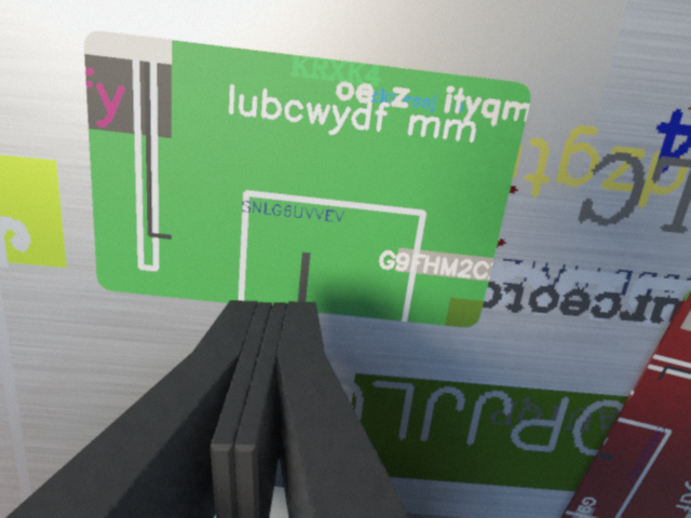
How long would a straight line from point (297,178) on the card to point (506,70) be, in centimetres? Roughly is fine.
~5 cm
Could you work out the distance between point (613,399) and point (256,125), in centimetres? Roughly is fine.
~11 cm
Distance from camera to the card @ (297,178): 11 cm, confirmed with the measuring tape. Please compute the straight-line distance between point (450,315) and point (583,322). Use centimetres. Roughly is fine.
~3 cm
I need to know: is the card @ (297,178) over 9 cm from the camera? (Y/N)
Y
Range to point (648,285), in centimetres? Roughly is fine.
~12 cm
